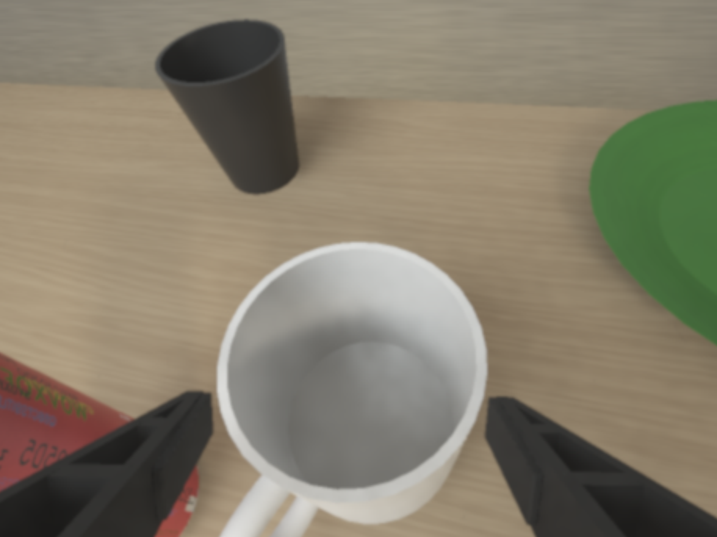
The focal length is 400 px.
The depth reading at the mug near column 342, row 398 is 20.5 cm.
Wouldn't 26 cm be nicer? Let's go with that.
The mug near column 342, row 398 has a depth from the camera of 20.5 cm.
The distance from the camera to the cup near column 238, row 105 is 23.2 cm.
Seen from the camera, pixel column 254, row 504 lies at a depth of 11.7 cm.
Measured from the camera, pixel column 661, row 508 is 7 cm away.
